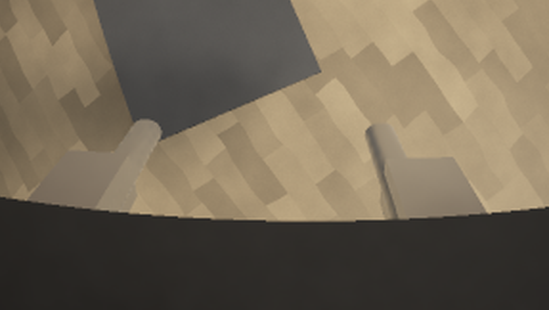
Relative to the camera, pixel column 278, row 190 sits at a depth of 0.24 metres.
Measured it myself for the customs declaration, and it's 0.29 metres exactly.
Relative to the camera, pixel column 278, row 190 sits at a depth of 0.29 metres.
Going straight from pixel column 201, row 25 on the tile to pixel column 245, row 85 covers 0.05 metres.
